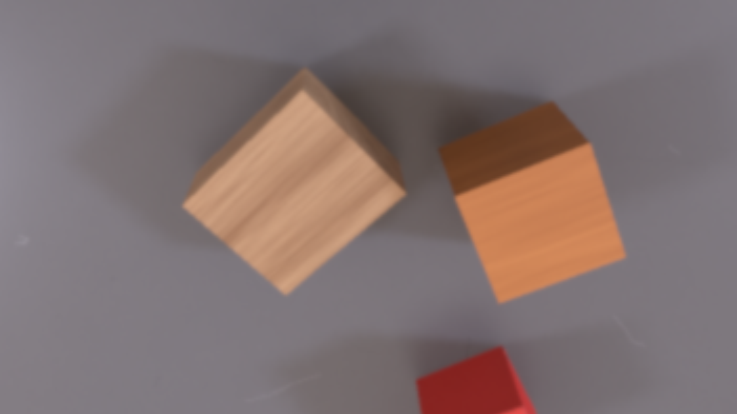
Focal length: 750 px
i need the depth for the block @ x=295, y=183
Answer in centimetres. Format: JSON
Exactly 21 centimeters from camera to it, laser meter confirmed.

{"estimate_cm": 21}

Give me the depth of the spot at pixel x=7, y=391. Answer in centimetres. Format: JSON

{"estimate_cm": 26.6}

